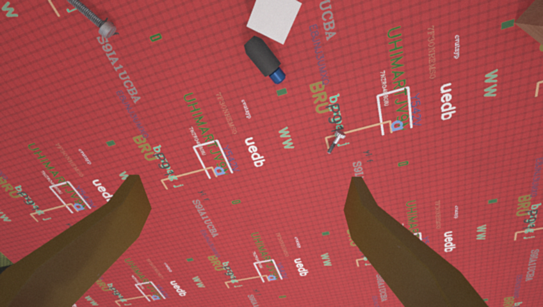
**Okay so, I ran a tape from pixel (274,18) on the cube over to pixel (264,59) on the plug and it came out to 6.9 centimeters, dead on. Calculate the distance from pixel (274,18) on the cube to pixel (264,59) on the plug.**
6.9 centimeters

